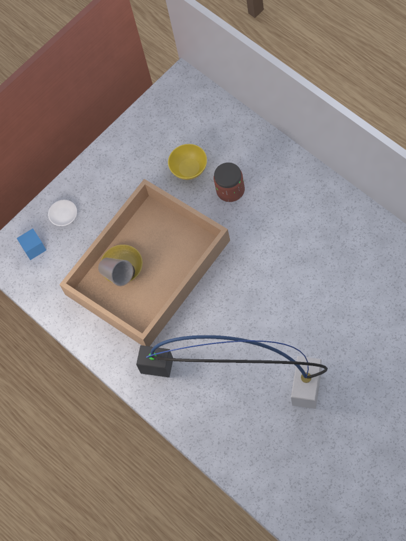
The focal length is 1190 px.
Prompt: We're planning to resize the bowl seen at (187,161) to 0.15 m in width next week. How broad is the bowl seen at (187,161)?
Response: about 0.11 m

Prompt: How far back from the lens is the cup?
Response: about 3.37 m

